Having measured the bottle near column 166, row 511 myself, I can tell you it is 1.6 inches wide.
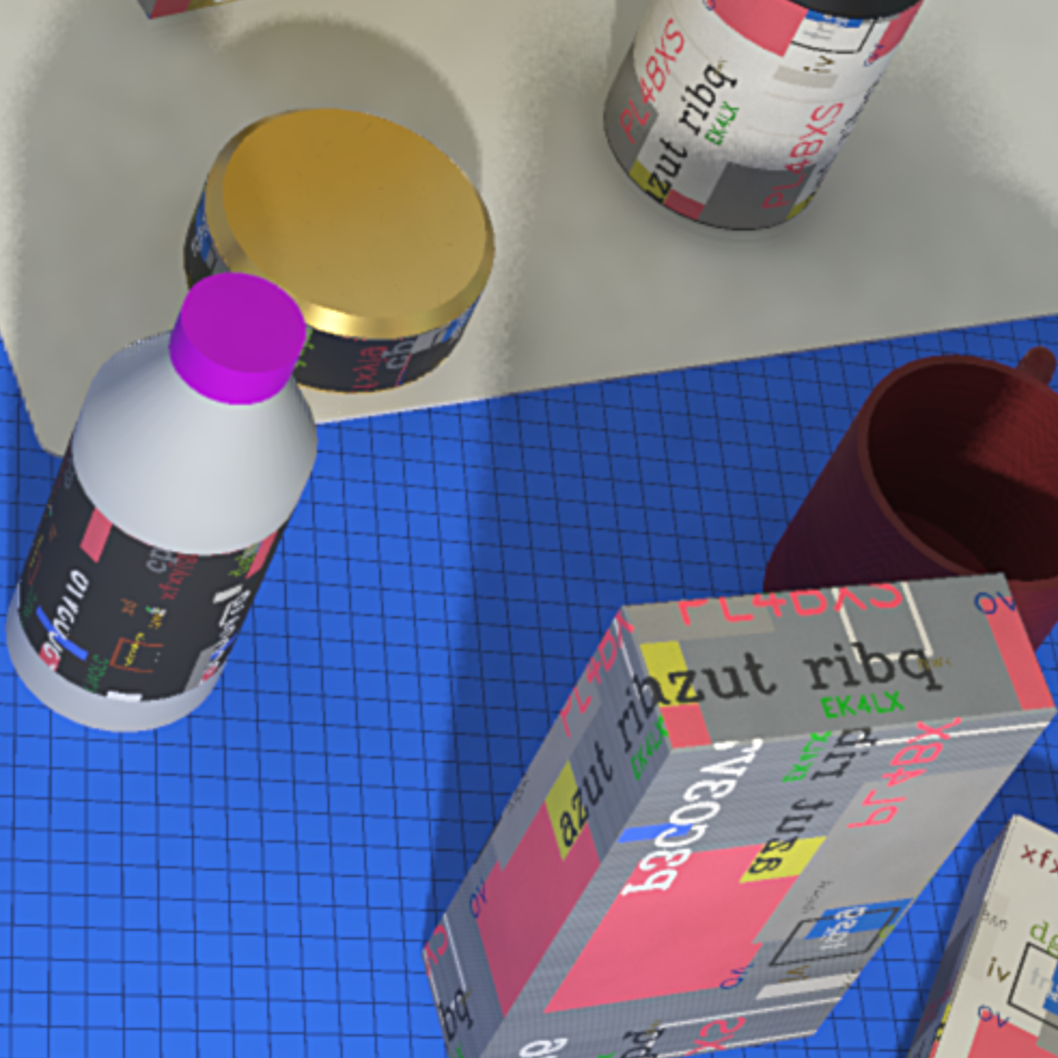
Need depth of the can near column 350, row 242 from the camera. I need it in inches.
28.6 inches
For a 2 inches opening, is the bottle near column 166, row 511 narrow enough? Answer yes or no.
Yes
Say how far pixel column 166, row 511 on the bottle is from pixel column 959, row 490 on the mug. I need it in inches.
8 inches
